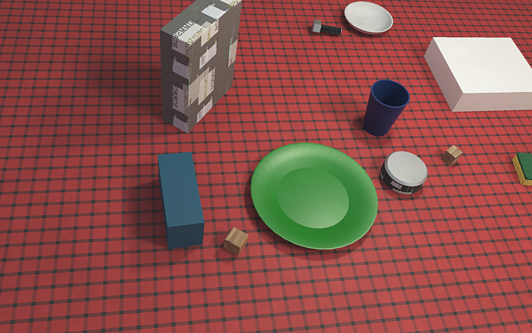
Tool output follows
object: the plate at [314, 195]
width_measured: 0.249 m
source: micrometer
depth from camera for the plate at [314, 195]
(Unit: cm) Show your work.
True size ≈ 24.9 cm (as stated)
Edge pixels: (251, 177), (376, 214)
Apparent size = √((376 − 251)² + (214 − 177)²) = 130 px
Focal length ≈ 520 px
Distance from the camera = focal length × true size ÷ apparent size = 520 × 24.9 ÷ 130 = 99.6 cm
